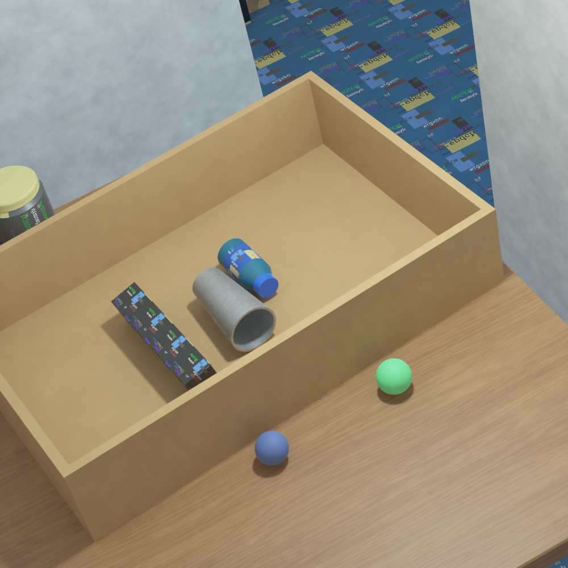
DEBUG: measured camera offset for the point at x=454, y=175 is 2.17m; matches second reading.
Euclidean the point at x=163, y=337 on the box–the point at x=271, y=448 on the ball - 0.17m.
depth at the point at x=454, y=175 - 2.17m.
